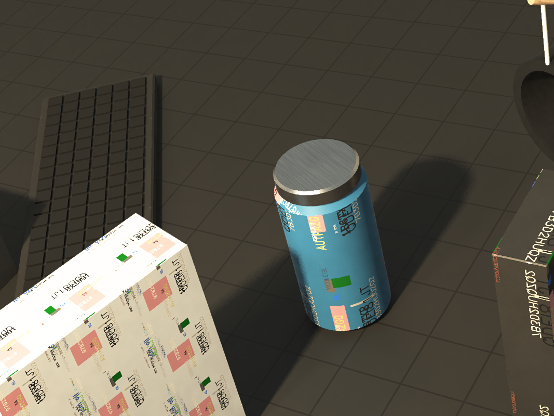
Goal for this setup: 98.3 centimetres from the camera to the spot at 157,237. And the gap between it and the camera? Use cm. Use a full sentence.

The z-distance from the camera to the spot at 157,237 is 82.1 centimetres.

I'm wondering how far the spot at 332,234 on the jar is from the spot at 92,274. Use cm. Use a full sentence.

From the spot at 332,234 on the jar to the spot at 92,274 it is 20.1 centimetres.

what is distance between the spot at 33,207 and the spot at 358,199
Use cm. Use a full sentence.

From the spot at 33,207 to the spot at 358,199 it is 41.1 centimetres.

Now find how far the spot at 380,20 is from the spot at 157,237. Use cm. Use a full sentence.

Taking depth into account, the spot at 157,237 and the spot at 380,20 are 60.8 centimetres apart.

